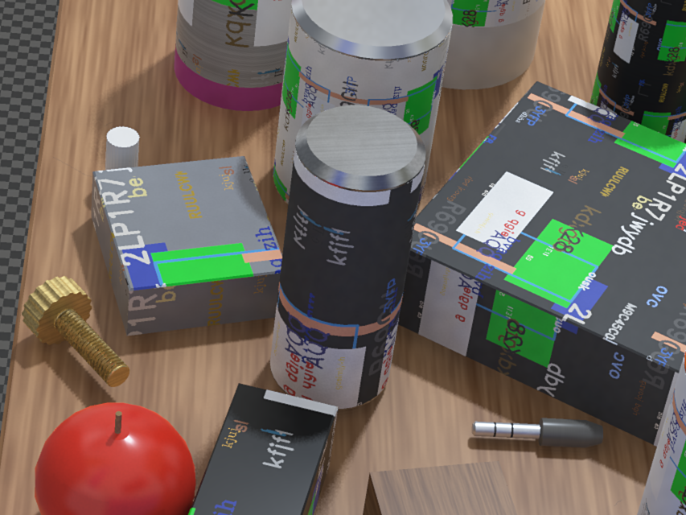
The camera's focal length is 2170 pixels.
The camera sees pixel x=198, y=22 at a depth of 106.8 centimeters.
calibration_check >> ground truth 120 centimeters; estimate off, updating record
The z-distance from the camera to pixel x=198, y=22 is 120 centimeters.
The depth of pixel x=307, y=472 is 97.4 centimeters.
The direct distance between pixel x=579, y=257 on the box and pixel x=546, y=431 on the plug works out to 9.3 centimeters.
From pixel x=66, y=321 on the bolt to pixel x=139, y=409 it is 11 centimeters.
